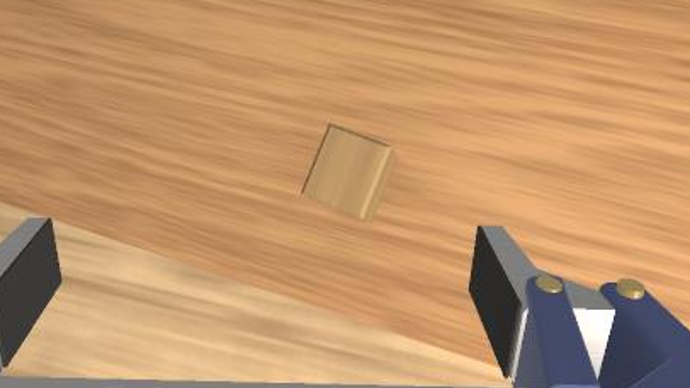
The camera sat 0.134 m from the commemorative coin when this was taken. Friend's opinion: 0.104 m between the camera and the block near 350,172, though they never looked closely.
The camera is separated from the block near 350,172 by 0.224 m.
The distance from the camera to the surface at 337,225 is 0.254 m.
